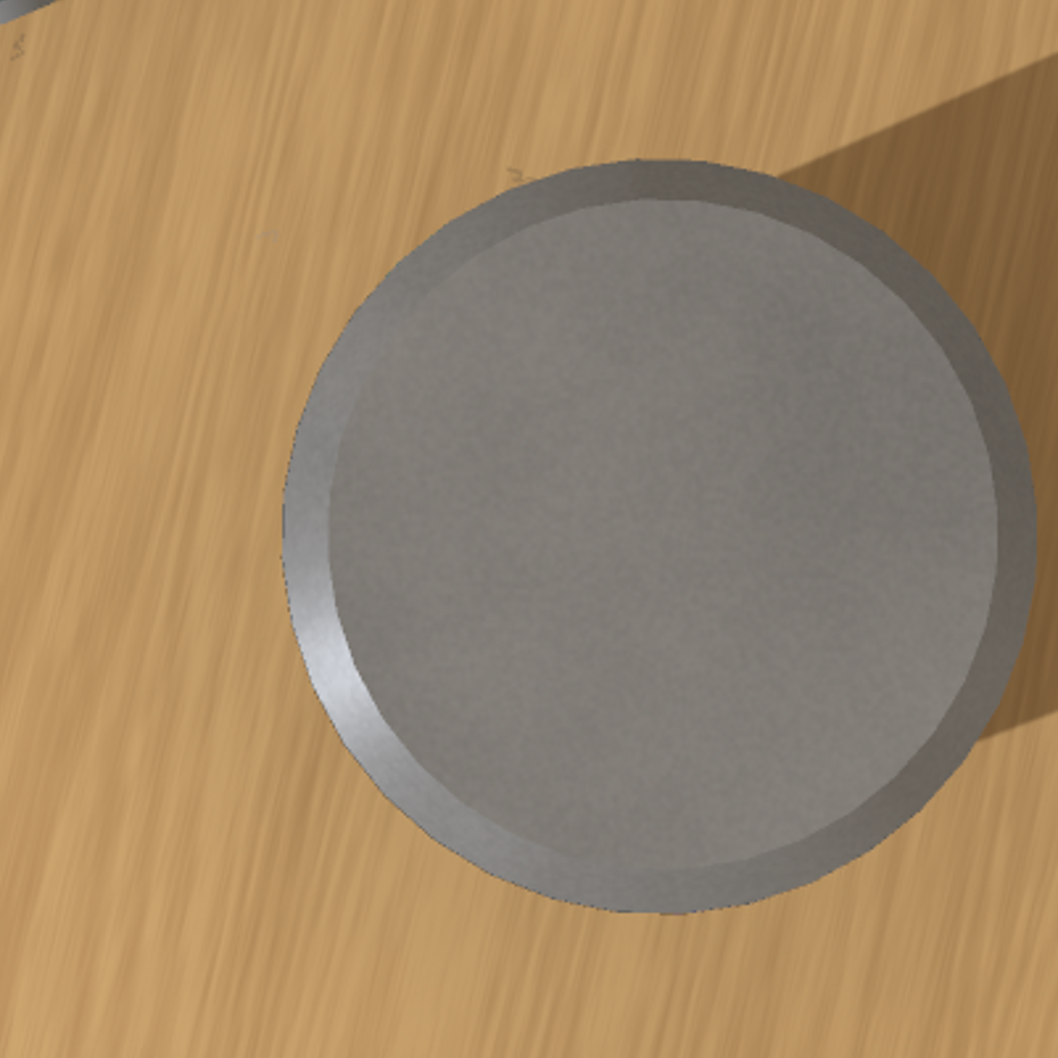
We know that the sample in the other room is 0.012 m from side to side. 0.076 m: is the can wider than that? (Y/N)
N
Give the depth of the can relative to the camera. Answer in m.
0.391 m
